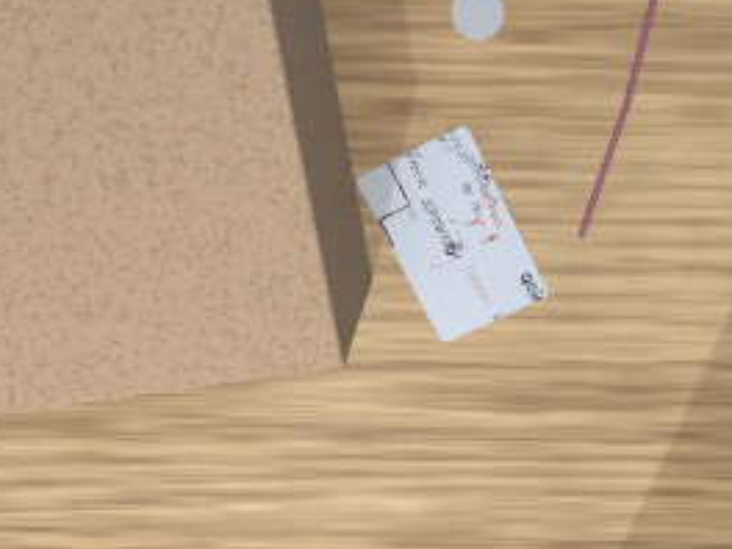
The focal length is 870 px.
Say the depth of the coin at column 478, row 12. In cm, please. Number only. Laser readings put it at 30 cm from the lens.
30
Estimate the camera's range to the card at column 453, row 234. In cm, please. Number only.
32.6
